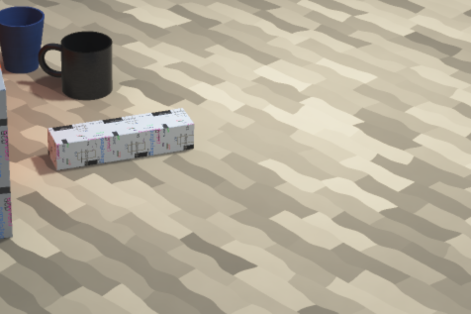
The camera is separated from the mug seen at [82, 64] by 1.98 metres.
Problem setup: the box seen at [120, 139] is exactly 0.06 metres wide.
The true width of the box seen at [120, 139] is 0.06 metres.
